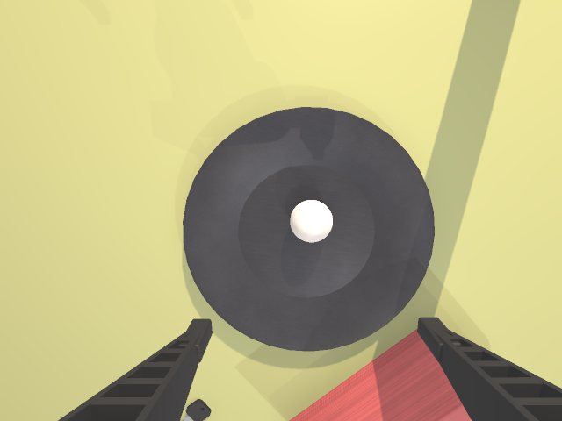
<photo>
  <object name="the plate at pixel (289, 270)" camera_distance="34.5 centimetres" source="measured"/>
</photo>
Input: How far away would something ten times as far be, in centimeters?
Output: 345 centimetres
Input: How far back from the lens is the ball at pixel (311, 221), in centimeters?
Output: 28.7 centimetres
